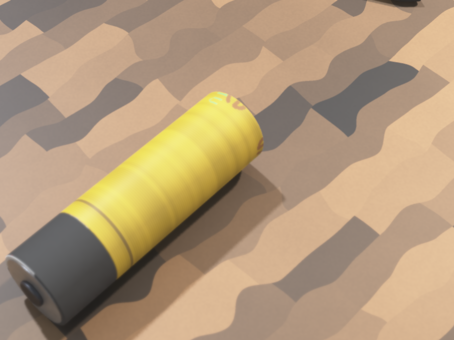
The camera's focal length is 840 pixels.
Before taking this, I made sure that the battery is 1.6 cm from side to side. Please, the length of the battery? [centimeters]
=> 5.7 cm
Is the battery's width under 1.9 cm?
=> Yes
